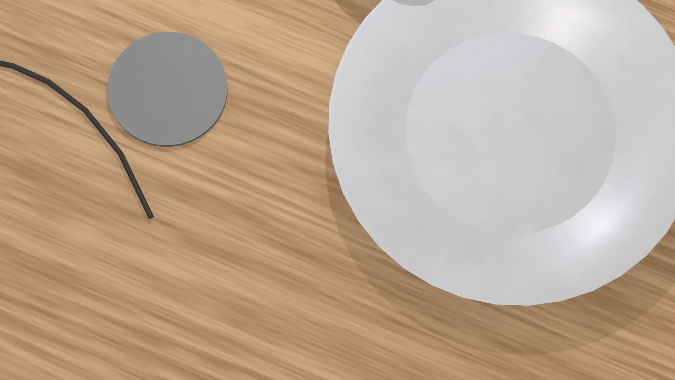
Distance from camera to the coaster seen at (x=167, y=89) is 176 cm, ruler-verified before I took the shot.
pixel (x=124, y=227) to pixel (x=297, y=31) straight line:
26 cm
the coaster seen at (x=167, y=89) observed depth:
176 cm
